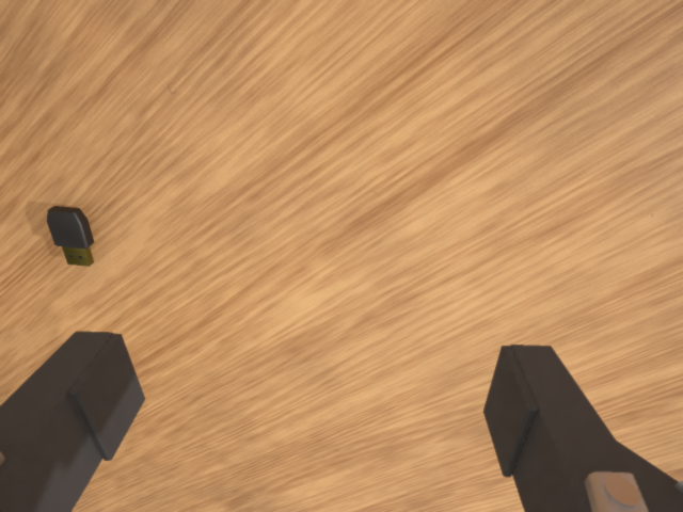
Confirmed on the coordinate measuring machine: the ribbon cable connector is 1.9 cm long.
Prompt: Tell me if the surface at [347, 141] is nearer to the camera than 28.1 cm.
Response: Yes.

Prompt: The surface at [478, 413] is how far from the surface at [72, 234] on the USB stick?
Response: Approx. 26 cm.

